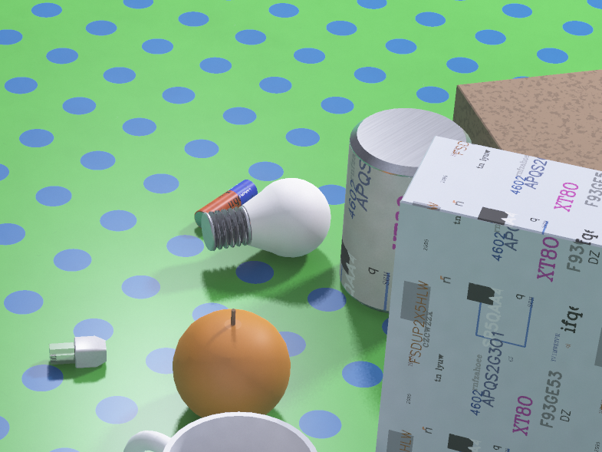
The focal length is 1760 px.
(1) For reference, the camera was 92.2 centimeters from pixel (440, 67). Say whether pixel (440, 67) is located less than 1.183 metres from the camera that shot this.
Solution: yep
